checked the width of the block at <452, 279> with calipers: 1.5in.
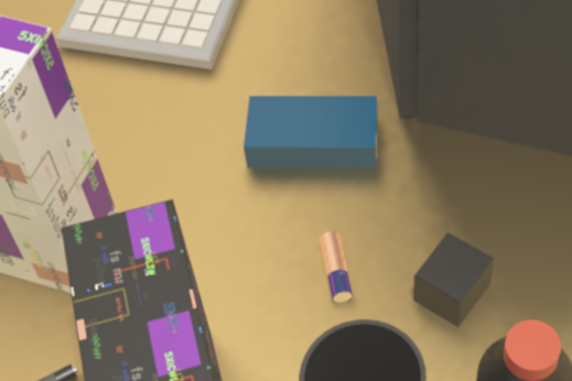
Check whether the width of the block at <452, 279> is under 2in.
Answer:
yes
